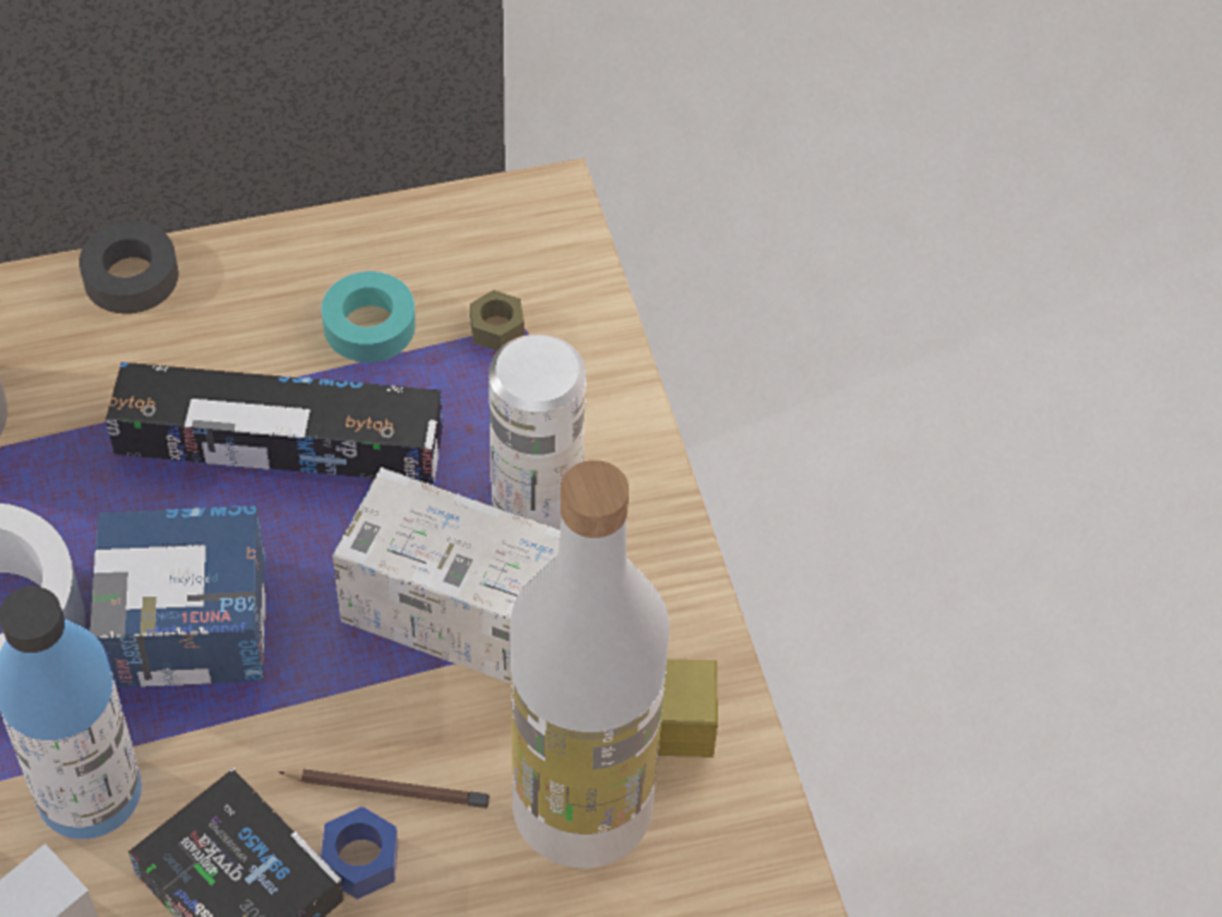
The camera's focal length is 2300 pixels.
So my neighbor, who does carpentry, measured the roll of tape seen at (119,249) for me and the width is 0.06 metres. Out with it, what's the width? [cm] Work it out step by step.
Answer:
Actual span ~ 6.0 cm, as given
So the width is 6.0 cm.
